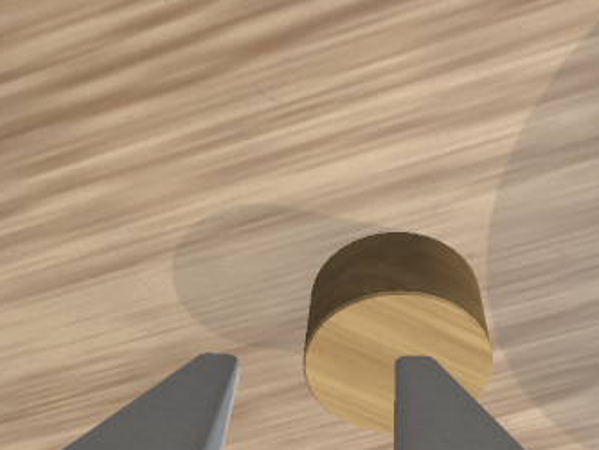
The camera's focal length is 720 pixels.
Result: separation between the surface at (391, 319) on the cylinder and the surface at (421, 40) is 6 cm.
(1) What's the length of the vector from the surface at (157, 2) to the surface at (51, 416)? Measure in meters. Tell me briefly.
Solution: I get 0.126 m.
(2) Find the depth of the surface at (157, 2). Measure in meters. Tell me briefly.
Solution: It's 0.147 m away.
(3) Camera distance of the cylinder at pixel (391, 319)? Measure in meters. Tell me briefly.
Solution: The depth is 0.156 m.
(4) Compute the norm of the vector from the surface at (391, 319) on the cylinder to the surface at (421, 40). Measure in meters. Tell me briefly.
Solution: I'll go with the given 0.06 m.
